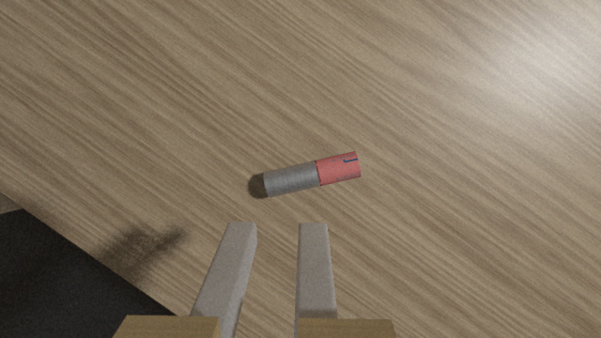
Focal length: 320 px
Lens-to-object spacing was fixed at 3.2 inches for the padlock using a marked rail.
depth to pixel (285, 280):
9.5 inches.
